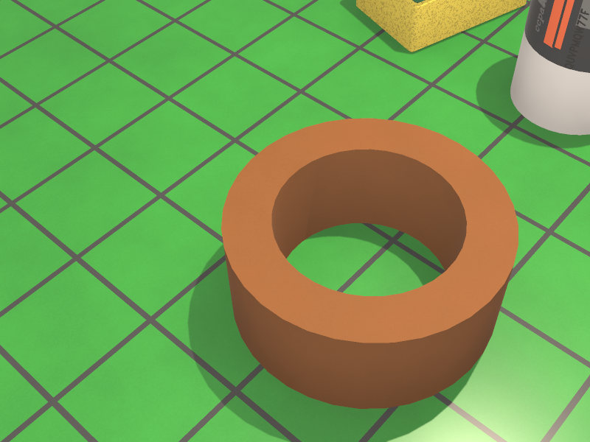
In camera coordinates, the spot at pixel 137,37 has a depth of 467 mm.
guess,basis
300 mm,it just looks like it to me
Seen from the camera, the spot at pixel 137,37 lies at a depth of 467 mm.
